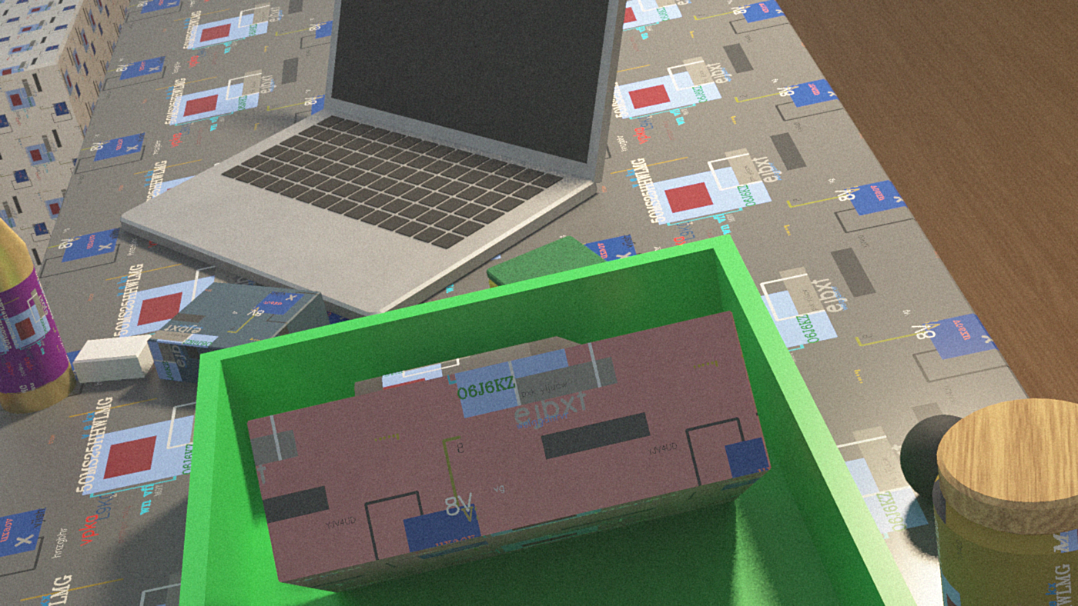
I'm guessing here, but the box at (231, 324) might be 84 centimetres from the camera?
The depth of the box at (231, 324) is 110 centimetres.
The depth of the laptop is 132 centimetres.
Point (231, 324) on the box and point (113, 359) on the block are 8 centimetres apart.
